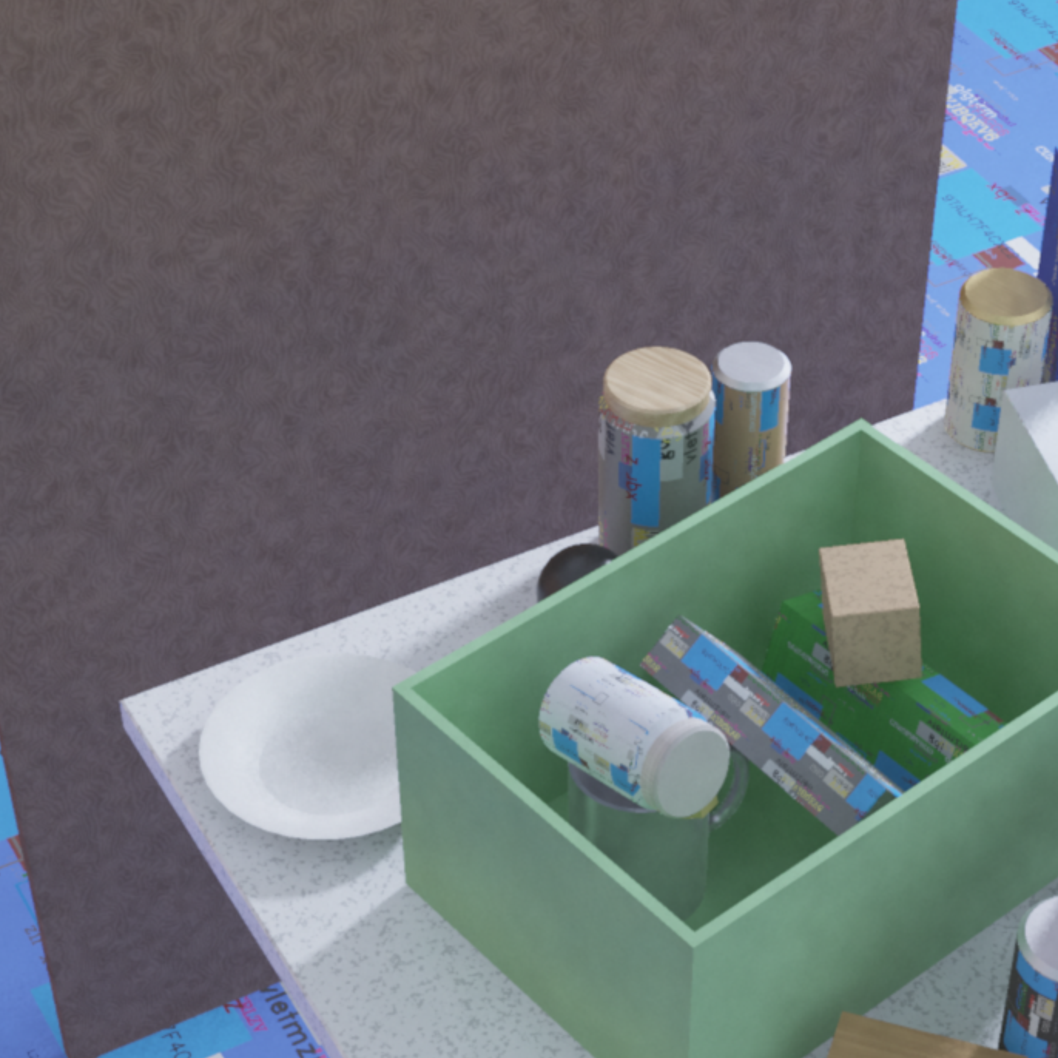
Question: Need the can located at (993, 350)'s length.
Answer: 0.13 m.

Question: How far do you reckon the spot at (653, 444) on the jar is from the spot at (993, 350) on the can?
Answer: 0.28 m.

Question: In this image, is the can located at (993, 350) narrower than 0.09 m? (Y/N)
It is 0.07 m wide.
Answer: Y.

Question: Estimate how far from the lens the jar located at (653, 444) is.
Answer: 1.96 m.

